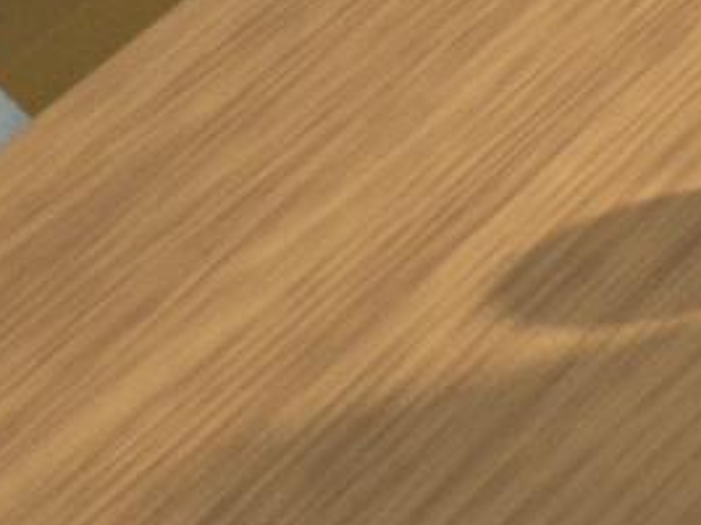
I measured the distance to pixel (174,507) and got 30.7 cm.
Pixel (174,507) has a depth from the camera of 30.7 cm.
